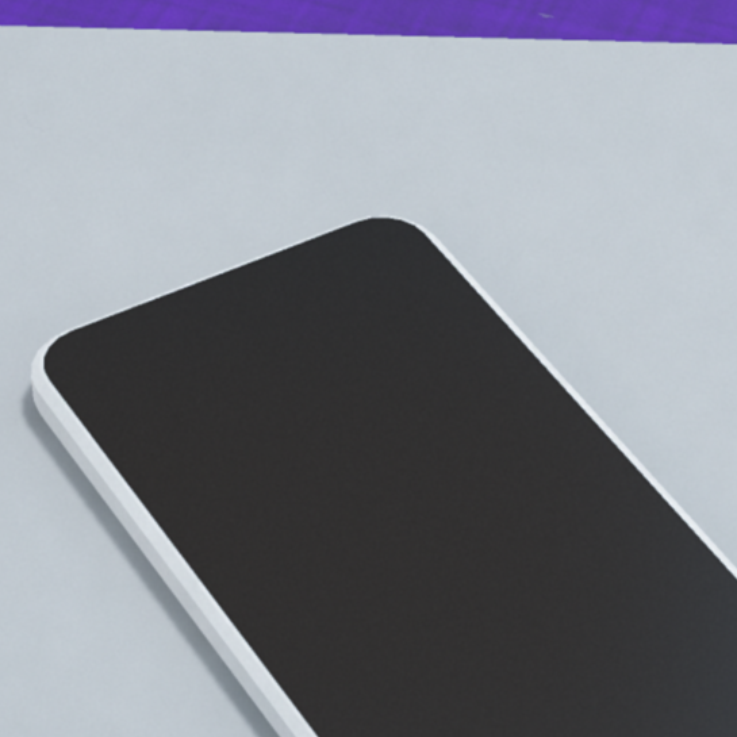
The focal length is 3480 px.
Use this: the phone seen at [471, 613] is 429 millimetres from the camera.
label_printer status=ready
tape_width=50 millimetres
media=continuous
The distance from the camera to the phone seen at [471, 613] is 429 millimetres.
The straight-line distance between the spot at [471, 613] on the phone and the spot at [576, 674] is 16 millimetres.
